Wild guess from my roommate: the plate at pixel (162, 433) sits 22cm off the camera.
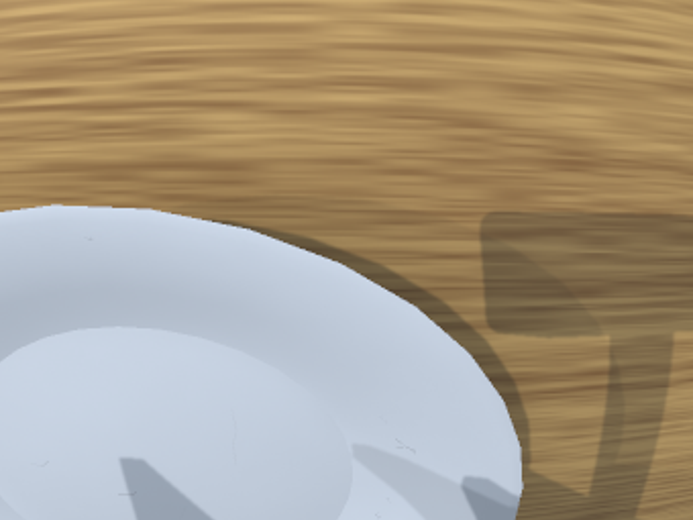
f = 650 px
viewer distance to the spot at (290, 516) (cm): 19
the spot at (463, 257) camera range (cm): 15
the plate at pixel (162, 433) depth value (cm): 17
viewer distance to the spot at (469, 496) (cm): 17
